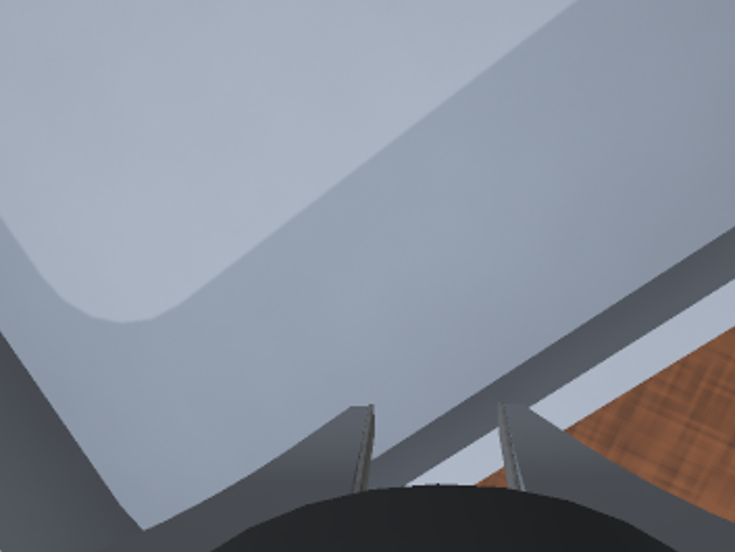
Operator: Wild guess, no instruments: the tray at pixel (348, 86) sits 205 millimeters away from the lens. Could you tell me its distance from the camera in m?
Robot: 0.155 m
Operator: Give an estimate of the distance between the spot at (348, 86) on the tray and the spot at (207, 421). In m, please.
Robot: 0.102 m
